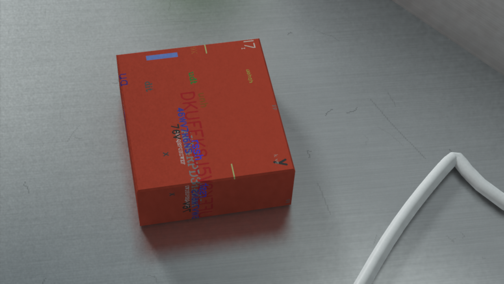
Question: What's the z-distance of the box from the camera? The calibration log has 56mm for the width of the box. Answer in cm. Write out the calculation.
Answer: Actual span = 5.6 cm (as stated)
Edge pixels: (127, 140), (281, 118)
Apparent span = √((281 - 127)² + (140 - 118)²) = 156 px
Focal length ≈ 980 px
Depth = focal length × actual span / apparent span = 980 × 5.6 / 156 = 35.2 cm
